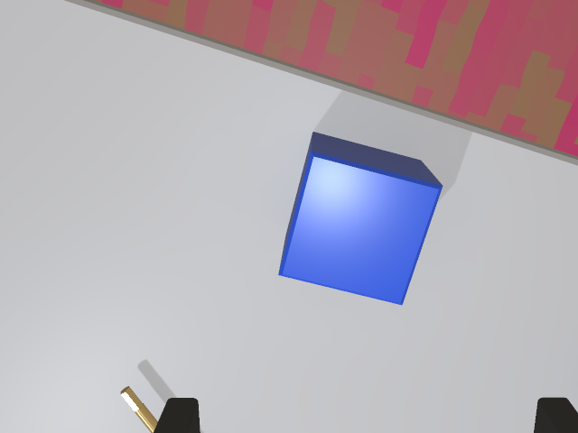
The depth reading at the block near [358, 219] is 0.176 metres.
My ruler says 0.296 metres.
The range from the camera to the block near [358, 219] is 0.296 metres.
